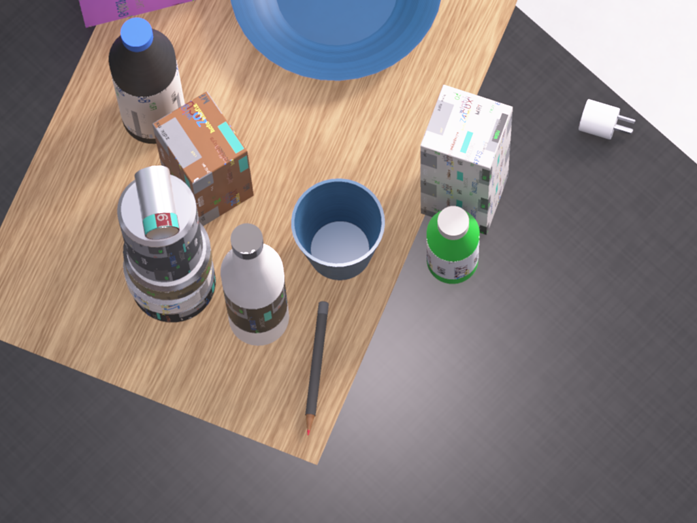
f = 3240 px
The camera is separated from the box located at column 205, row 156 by 3.14 meters.
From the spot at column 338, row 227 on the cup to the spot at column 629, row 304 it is 0.3 meters.
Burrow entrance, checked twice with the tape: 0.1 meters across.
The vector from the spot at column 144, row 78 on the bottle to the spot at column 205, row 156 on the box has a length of 0.1 meters.
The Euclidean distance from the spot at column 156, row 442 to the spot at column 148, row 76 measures 0.36 meters.
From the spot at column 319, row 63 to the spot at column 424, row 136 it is 0.25 meters.
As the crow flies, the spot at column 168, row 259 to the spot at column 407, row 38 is 0.4 meters.
